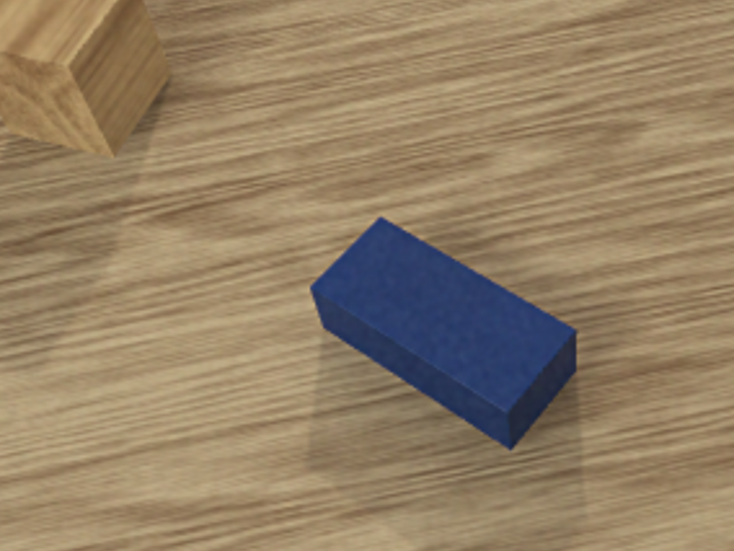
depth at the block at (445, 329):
367 mm
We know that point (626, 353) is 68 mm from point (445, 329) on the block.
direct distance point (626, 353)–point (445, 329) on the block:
68 mm
